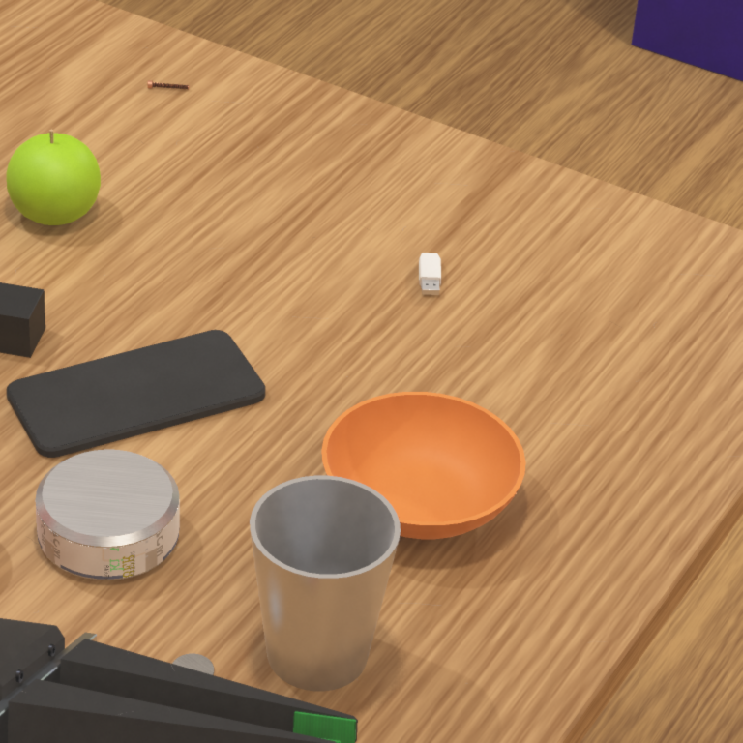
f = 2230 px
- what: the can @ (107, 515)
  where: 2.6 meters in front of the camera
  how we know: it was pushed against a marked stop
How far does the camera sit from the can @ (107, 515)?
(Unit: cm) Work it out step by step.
Distance from the camera = 260.0 cm (given)
There's nothing to calculate: the depth is 260.0 cm.
